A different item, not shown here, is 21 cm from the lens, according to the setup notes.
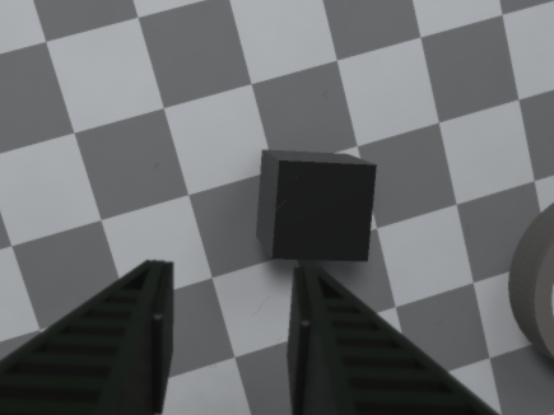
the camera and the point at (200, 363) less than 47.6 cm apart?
Yes.
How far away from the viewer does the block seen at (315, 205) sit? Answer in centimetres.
Roughly 29.1 cm.
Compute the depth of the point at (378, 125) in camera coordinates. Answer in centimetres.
Roughly 33.3 cm.
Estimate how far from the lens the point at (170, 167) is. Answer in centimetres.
Roughly 31.8 cm.
